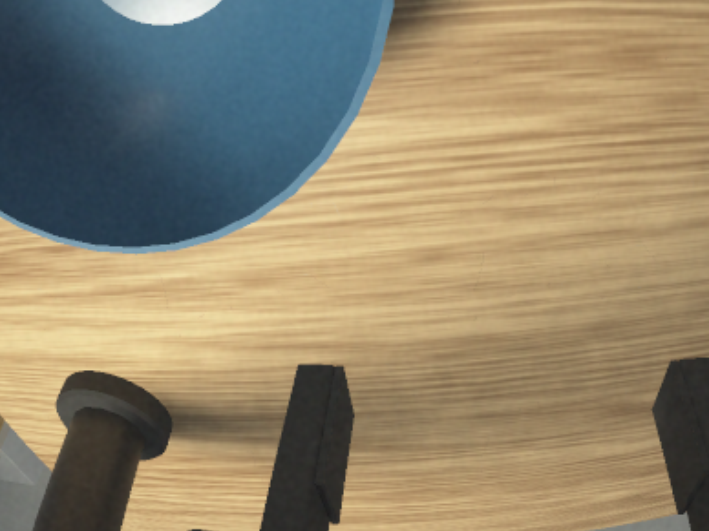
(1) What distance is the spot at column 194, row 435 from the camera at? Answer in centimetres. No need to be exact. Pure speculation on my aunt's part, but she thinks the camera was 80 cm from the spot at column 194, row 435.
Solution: 43
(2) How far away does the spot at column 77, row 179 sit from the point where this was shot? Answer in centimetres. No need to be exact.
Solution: 22
